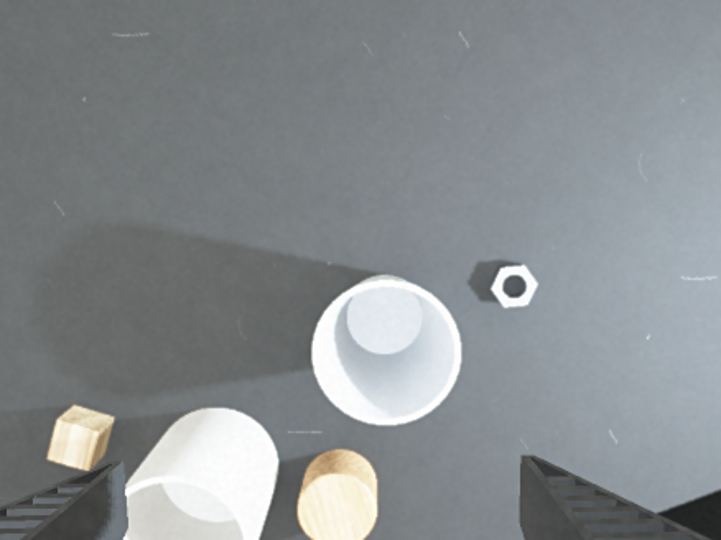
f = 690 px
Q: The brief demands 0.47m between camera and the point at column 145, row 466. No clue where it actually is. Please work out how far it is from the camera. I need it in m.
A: about 0.402m
